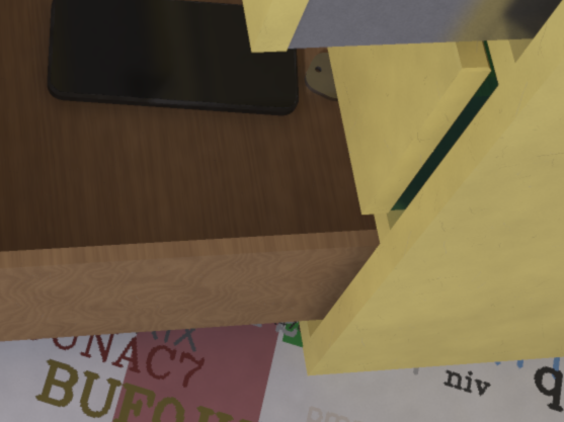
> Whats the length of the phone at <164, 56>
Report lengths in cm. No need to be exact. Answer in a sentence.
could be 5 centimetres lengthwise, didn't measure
It measures roughly 15 centimetres.
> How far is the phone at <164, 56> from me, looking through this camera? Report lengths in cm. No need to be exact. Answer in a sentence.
It's 80 centimetres away.
